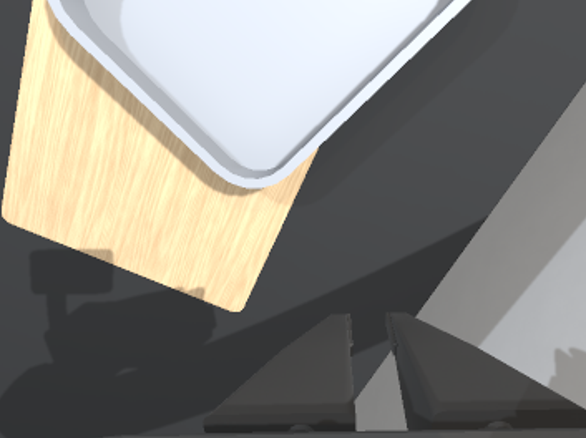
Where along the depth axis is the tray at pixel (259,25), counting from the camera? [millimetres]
Approx. 307 millimeters.
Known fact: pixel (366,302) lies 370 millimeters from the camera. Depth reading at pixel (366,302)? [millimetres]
370 millimeters.
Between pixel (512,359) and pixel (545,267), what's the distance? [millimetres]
Approx. 153 millimeters.
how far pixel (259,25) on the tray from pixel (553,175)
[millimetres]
Approx. 609 millimeters.
